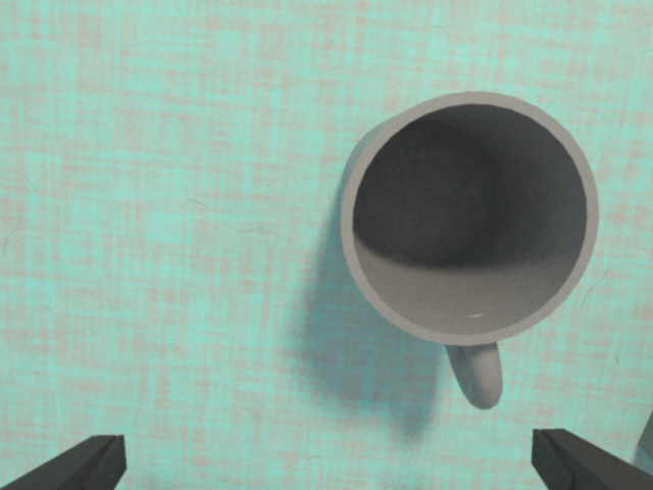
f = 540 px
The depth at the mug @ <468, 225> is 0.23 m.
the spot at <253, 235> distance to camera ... 0.24 m.
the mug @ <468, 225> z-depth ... 0.23 m.
